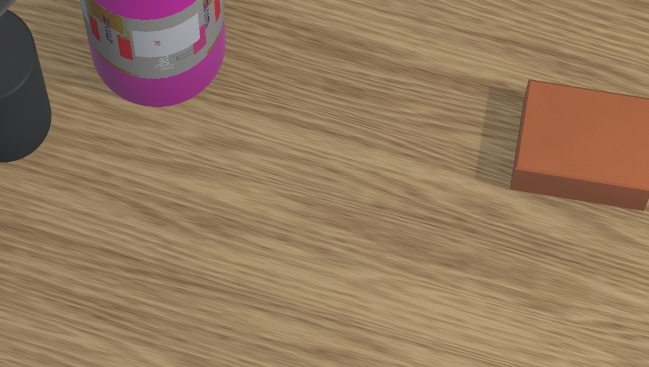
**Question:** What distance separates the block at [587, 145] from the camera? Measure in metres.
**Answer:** 1.31 m

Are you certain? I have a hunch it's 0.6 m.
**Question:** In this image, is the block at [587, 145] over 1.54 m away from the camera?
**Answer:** no

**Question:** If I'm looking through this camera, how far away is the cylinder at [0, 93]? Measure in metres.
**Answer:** 1.26 m

